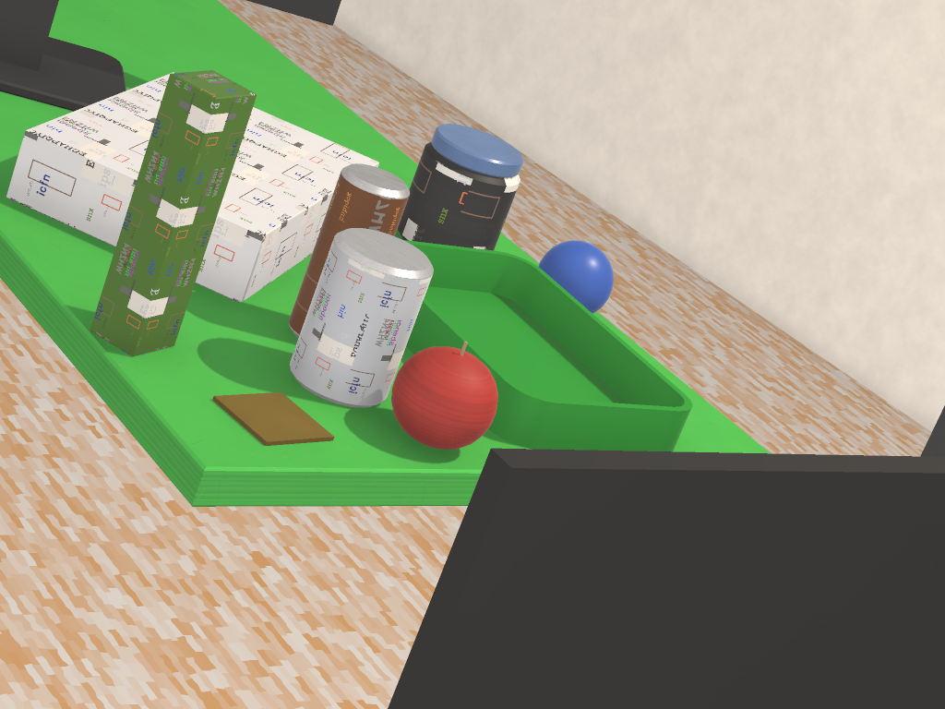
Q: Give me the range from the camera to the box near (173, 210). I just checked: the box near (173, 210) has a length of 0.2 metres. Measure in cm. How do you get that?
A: Real size: about 20.0 cm (as stated)
Edges: (126, 353), (217, 73)
Apparent size = sqrt((217 - 126)^2 + (353 - 73)^2) = 294 px
Focal length: about 2170 px
Distance from the camera = focal length * real size / apparent size = 2170 * 20.0 / 294 = 147.6 cm
